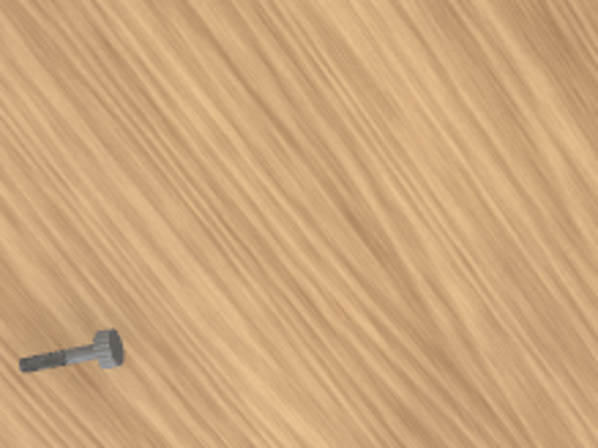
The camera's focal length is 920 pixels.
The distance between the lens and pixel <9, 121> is 174 mm.
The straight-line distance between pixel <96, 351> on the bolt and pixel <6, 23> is 59 mm.
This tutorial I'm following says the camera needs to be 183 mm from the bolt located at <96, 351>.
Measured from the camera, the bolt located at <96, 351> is 172 mm away.
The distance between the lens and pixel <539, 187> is 166 mm.
